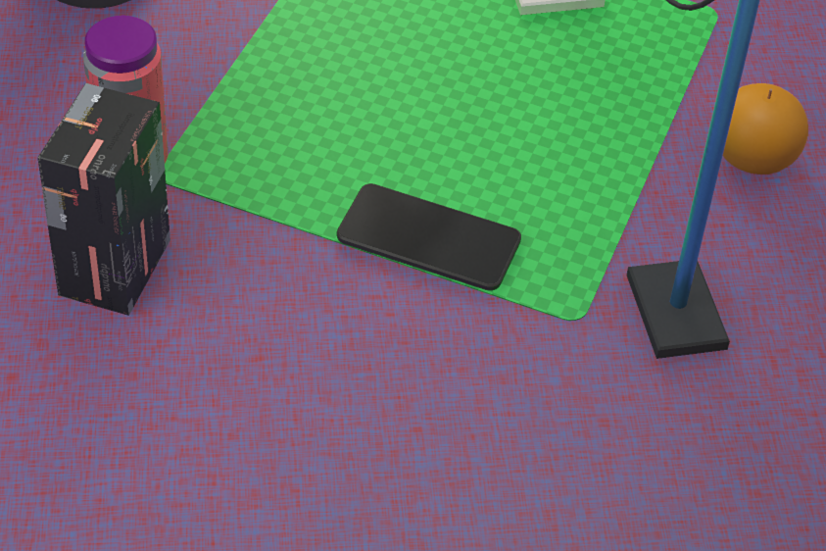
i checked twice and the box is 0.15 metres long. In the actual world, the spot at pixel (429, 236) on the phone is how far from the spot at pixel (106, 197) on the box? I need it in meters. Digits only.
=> 0.24
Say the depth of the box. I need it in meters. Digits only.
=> 1.11
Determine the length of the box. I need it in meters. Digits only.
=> 0.15
